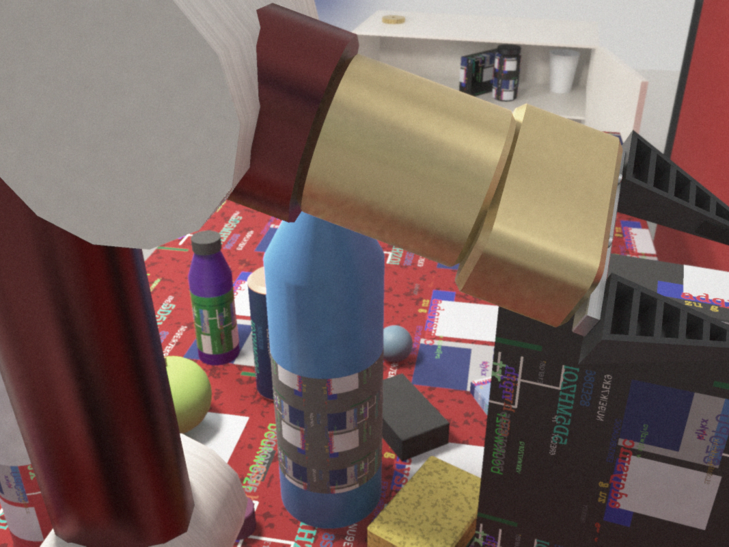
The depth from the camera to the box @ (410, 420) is 711 mm.
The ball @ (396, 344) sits 809 mm from the camera.
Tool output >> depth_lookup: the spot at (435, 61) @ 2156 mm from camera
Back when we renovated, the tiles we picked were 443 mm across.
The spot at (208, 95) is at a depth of 267 mm.
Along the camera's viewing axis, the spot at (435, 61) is 2156 mm out.
